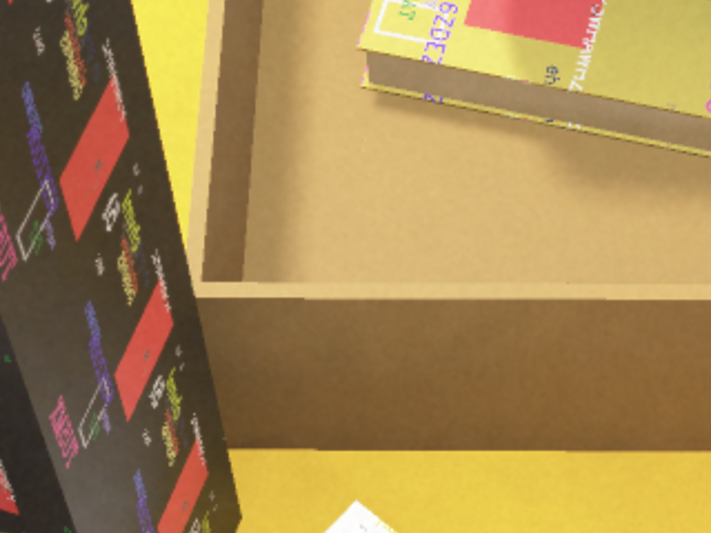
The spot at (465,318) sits 55.3 centimetres from the camera.
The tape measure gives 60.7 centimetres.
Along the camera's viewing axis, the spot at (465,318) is 60.7 centimetres out.
